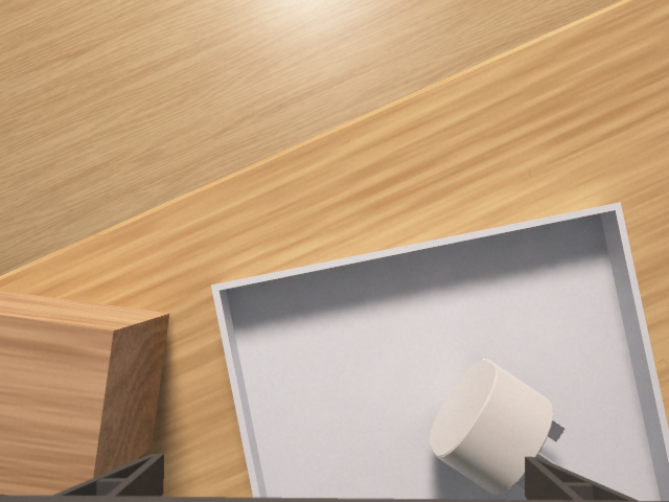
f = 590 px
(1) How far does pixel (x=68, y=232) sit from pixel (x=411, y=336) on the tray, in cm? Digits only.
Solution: 88.7
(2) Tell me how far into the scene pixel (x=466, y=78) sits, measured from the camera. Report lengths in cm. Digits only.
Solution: 25
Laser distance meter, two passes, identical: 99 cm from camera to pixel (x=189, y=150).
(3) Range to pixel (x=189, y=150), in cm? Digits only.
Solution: 99
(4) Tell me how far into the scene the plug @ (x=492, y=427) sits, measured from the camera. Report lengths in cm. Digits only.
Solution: 20
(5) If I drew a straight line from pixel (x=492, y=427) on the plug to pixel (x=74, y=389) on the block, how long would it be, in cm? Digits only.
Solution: 13.7
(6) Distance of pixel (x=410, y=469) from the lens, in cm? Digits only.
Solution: 24.4
